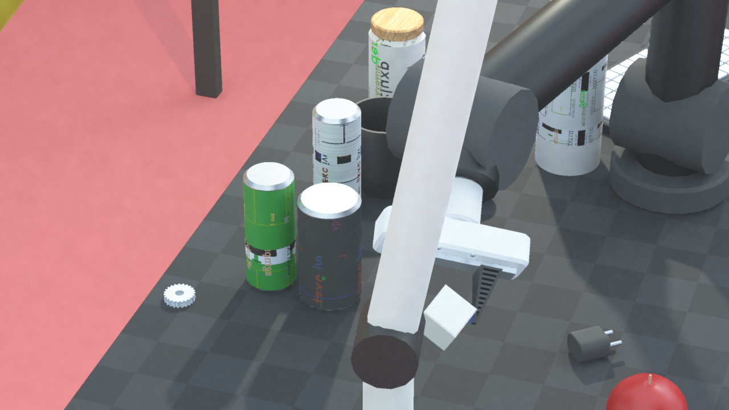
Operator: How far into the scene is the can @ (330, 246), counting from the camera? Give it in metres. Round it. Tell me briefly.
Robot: It's about 2.1 metres away.
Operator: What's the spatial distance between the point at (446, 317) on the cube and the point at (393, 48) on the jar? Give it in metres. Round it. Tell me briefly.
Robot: Around 0.6 metres.
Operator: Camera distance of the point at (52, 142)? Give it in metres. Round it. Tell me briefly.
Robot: Approximately 4.2 metres.
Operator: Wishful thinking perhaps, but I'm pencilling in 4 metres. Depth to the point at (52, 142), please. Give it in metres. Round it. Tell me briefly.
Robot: The depth is 4.2 metres.
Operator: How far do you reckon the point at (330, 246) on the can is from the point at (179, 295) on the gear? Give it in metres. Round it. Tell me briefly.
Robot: Straight line: 0.2 metres.
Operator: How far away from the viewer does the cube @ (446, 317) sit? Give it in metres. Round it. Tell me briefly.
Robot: It's 1.9 metres away.
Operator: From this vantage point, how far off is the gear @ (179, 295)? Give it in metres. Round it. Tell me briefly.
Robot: Depth: 2.1 metres.
